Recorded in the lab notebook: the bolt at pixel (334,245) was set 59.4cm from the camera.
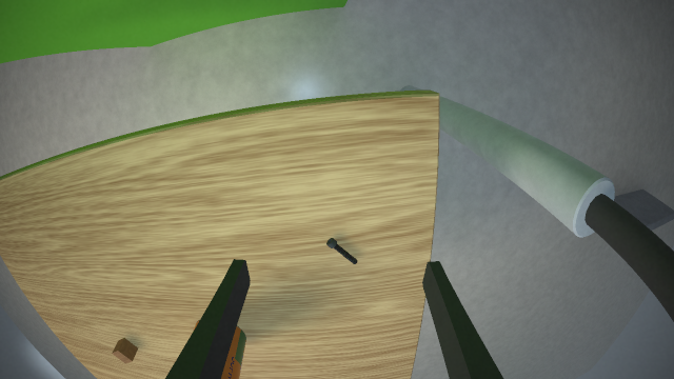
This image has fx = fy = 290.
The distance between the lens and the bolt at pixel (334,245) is 59.4cm.
